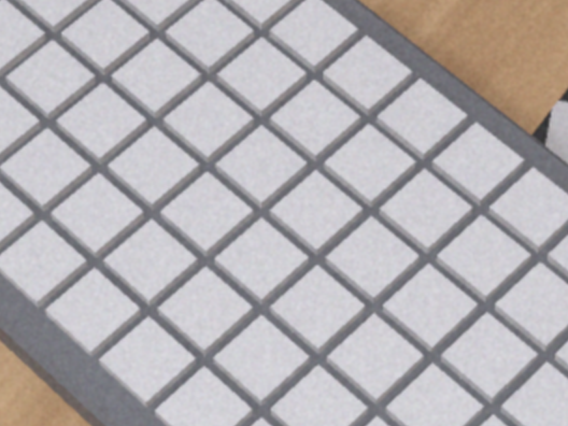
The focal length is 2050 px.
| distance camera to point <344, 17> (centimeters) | 53.6 |
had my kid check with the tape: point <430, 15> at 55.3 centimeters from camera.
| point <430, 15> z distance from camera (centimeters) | 55.3 |
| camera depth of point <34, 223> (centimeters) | 50.6 |
